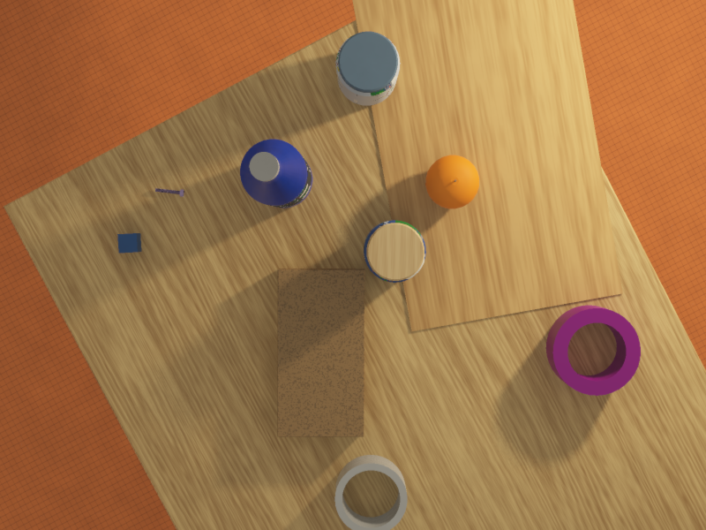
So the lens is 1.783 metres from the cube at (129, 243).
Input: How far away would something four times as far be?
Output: 7.132 metres
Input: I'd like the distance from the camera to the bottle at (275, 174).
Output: approximately 1.406 metres
